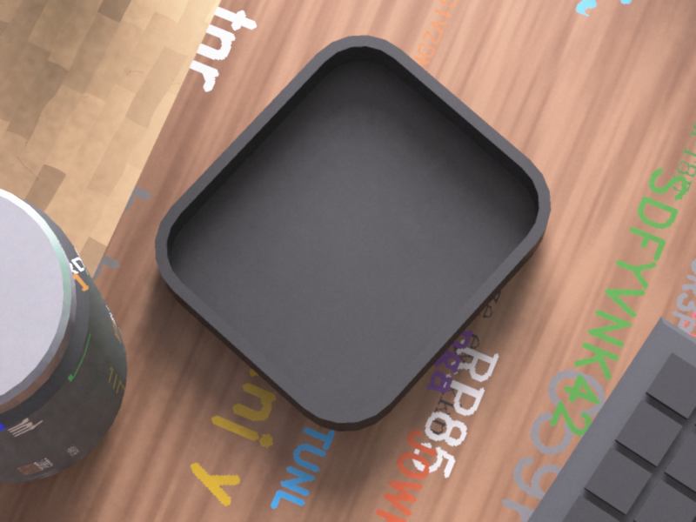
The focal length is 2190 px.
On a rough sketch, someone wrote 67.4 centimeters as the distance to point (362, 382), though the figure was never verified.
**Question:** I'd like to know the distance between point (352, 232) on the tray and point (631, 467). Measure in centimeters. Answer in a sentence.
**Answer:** In the real scene, point (352, 232) on the tray and point (631, 467) are separated by 12.4 centimeters, point to point.

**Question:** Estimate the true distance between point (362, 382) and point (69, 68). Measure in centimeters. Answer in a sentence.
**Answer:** Going straight from point (362, 382) to point (69, 68) covers 15.2 centimeters.

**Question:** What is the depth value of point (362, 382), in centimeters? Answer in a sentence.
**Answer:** The distance between the lens and point (362, 382) is 74 centimeters.

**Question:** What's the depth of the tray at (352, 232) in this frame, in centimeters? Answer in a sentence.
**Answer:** The camera is separated from the tray at (352, 232) by 75.2 centimeters.

